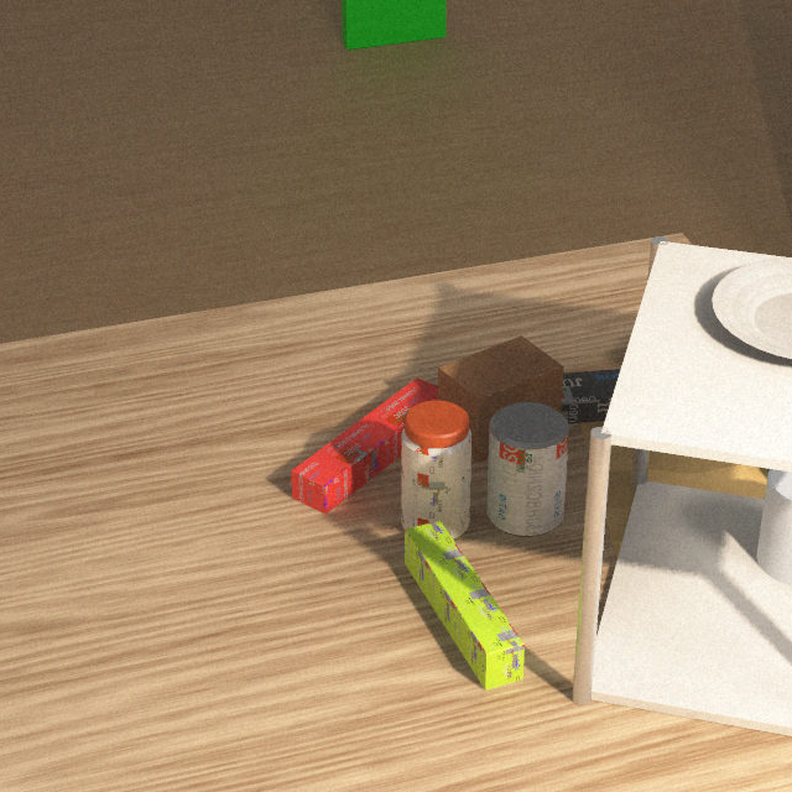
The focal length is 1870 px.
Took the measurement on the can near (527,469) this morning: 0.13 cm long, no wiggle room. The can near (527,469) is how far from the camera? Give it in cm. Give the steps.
0.13 cm can't be right, so I'll go by the picture.
Actual size: about 12.6 cm
Edge pixels: (525, 536), (529, 403)
Apparent size = sqrt((529 - 525)^2 + (536 - 403)^2) = 133 px
Distance from the camera = focal length * actual size / apparent size = 1870 * 12.6 / 133 = 177.2 cm
